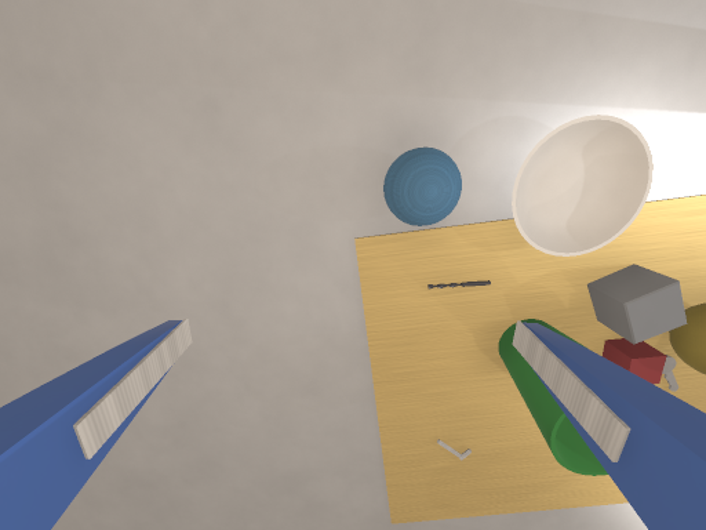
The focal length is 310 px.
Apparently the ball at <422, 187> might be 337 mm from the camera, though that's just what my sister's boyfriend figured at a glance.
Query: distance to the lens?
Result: Approximately 201 mm.
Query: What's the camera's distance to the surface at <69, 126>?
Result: That's 239 mm.
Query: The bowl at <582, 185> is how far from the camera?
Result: The bowl at <582, 185> sits about 249 mm away.
